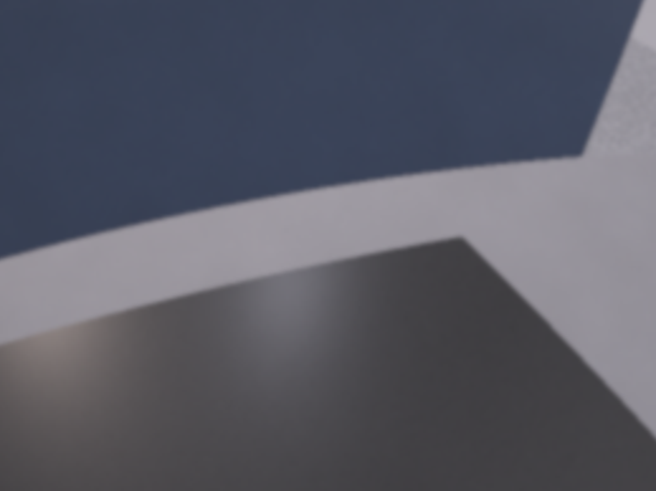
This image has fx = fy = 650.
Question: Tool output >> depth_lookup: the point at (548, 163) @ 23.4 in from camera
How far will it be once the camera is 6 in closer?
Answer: 17.4 in

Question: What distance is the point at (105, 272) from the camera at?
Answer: 15 in

